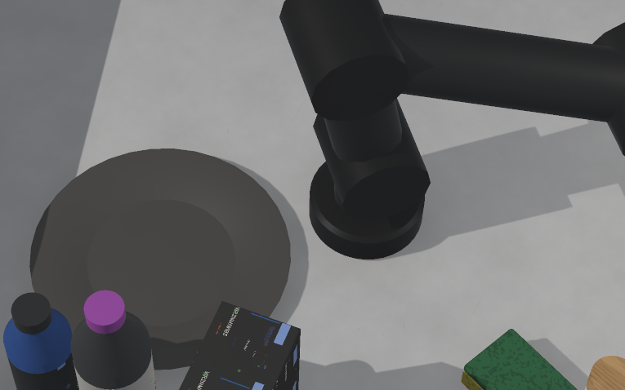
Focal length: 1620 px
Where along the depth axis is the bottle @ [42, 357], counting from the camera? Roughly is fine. about 126 cm
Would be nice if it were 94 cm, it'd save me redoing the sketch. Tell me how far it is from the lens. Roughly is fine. about 126 cm
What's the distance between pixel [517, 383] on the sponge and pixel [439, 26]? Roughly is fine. about 31 cm
